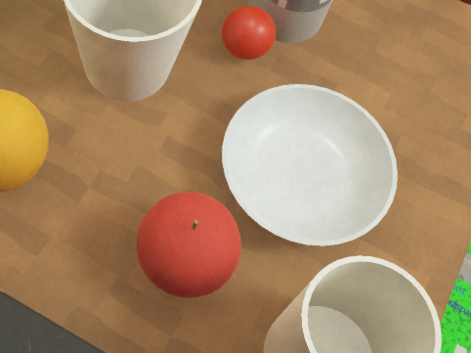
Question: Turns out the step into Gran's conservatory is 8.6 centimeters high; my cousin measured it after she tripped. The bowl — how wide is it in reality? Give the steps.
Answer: Depth ≈ 49.8 cm
Endpoints: (246, 102), (371, 227)
Apparent size = √((371 - 246)² + (227 - 102)²) = 177 px
Focal length ≈ 740 px
Real size = depth · apparent size / focal length = 49.8 · 177 / 740 = 11.9 cm
